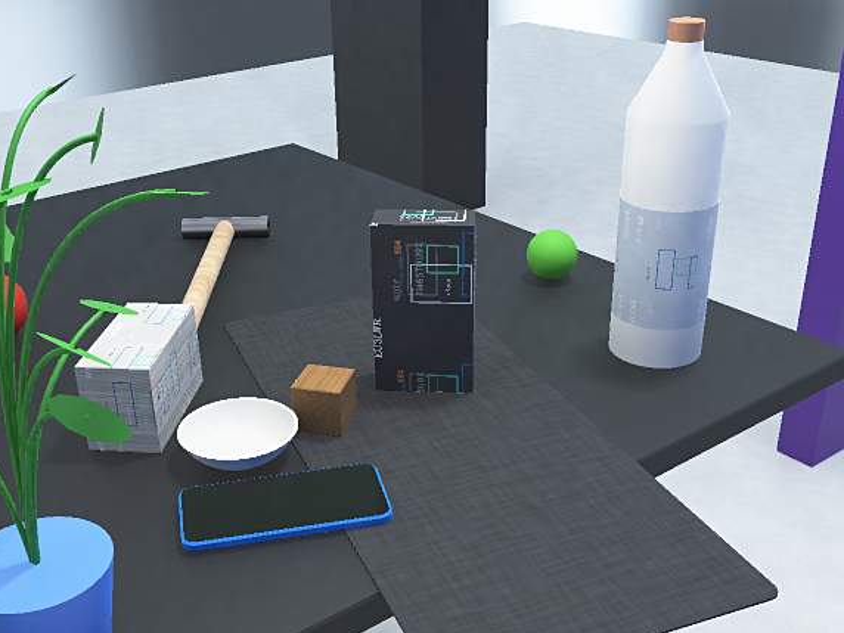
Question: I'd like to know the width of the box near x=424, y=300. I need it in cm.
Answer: ~8.8 centimeters.

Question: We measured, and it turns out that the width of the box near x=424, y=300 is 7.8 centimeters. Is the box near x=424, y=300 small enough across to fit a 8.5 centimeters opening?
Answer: Yes.

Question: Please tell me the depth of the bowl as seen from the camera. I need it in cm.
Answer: ~79.2 centimeters.

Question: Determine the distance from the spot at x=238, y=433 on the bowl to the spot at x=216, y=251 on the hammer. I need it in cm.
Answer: ~34.6 centimeters.

